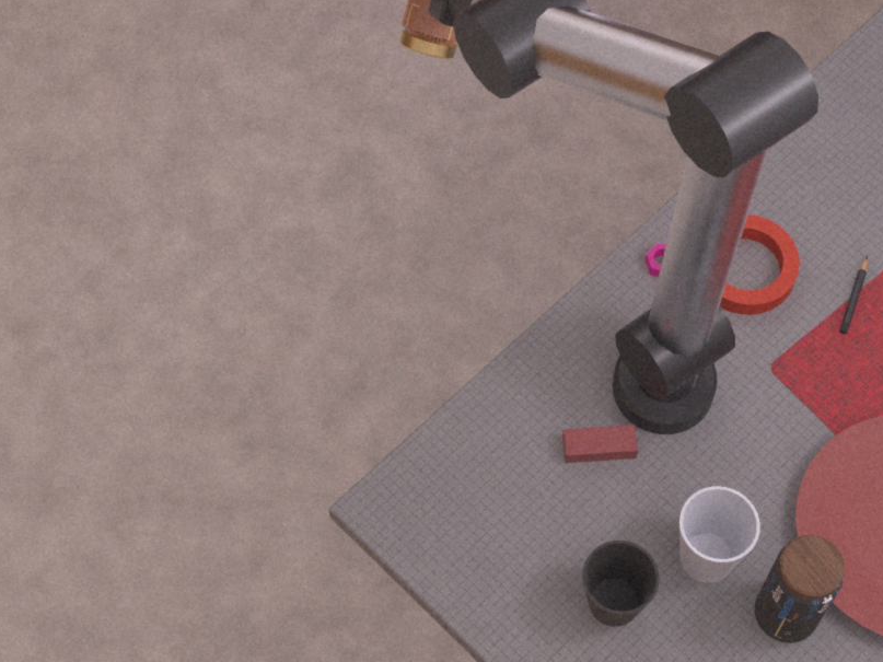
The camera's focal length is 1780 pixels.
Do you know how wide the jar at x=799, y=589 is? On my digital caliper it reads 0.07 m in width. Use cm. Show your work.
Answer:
Real size ≈ 7.0 cm (given)
No estimate is needed, so the answer is 7.0 cm.
